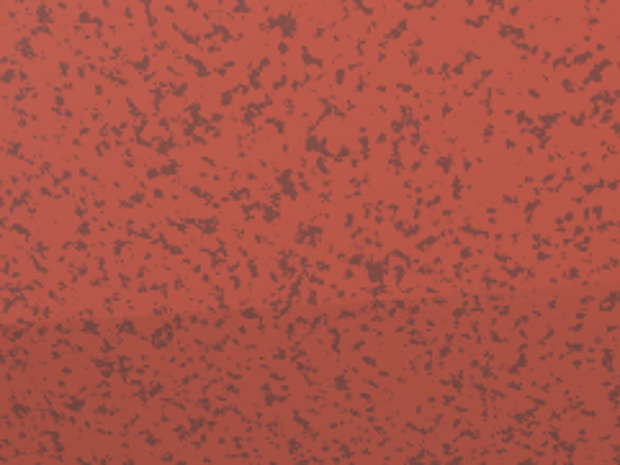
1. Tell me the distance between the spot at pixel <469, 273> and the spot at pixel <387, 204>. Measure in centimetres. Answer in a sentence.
The distance is about 3.3 centimetres.
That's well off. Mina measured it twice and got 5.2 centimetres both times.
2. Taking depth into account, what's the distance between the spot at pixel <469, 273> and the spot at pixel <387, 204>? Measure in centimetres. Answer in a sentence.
I get 5.2 centimetres.
